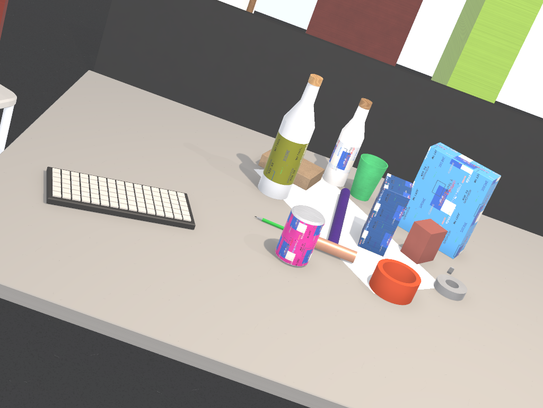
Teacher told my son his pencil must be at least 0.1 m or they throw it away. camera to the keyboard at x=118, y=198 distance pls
1.79 m

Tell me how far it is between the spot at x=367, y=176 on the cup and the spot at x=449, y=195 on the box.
0.22 m

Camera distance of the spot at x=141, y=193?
1.84 m

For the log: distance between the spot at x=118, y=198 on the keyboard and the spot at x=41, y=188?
0.15 m

